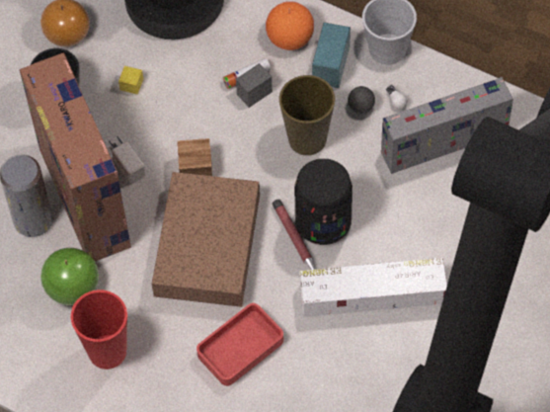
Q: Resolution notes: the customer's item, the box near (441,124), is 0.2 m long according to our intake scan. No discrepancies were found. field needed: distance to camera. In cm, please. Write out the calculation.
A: True size = 20.0 cm (given)
Endpoints: (381, 147), (512, 102)
Apparent size = √((512 − 381)² + (147 − 102)²) = 139 px
Focal length ≈ 1960 px
Depth = focal length × true size / apparent size = 1960 × 20.0 / 139 = 282.0 cm
